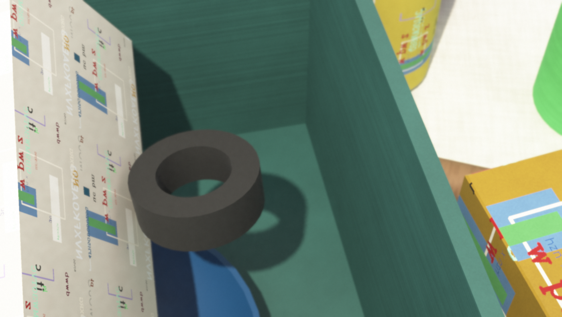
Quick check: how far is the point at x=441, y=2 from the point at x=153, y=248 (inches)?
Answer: 11.5
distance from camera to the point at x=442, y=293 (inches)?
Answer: 12.2
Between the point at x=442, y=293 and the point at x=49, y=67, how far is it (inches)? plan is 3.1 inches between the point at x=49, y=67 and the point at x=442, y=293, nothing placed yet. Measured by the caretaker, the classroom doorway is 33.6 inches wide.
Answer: 6.6
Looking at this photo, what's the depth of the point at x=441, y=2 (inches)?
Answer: 24.4
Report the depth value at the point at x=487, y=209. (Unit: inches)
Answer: 12.8
